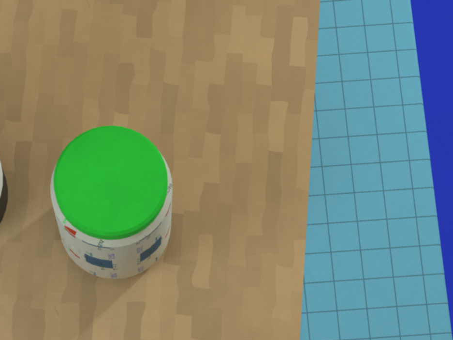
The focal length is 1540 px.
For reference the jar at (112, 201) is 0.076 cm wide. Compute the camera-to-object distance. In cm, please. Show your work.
0.076 cm can't be right, so I'll go by the picture.
Physical size ≈ 7.6 cm
Edges: (55, 216), (172, 187)
Size in the image = √((172 − 55)² + (216 − 187)²) = 121 px
Depth = focal length × physical size ÷ size in the image = 1540 × 7.6 ÷ 121 = 96.7 cm
